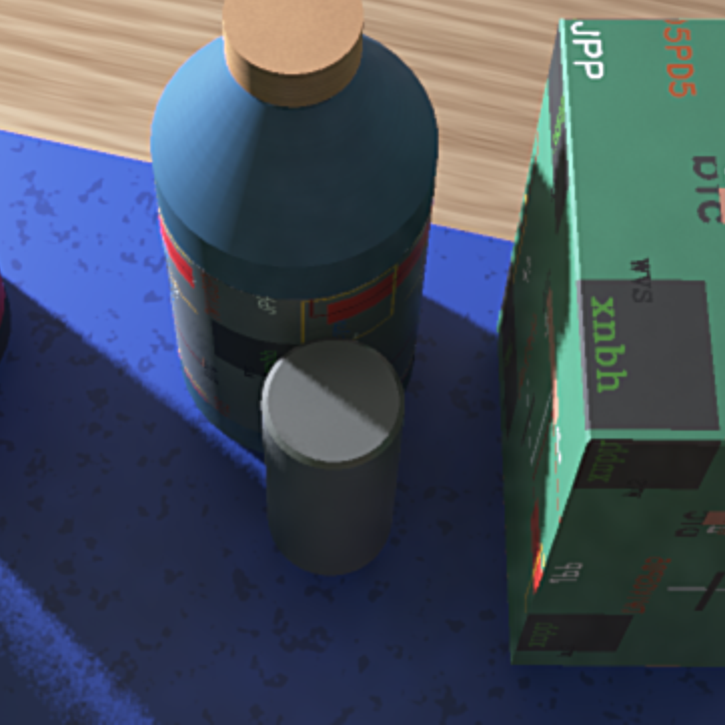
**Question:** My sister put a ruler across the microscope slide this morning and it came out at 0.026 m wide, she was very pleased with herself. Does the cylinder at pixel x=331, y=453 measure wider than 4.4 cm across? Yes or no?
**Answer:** No.

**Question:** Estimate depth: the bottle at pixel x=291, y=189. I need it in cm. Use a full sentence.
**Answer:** The bottle at pixel x=291, y=189 is at a depth of 42.9 cm.

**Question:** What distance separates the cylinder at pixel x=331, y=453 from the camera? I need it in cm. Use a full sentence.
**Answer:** Along the camera's viewing axis, the cylinder at pixel x=331, y=453 is 45.5 cm out.

